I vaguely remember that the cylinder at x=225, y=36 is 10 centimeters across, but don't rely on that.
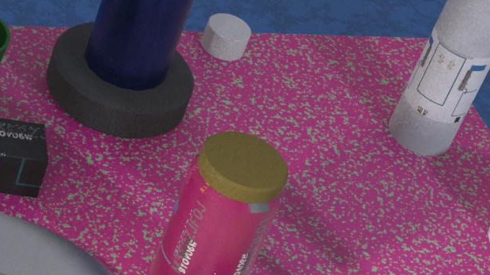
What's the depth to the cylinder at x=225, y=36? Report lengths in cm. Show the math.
Real span ≈ 4.0 cm
Opposite edges: (205, 29), (245, 44)
Span in pixels = sqrt((245 - 205)^2 + (44 - 29)^2) = 43 px
Focal length ≈ 1750 px
Depth = focal length * real span / span in pixels = 1750 * 4.0 / 43 = 162.8 cm
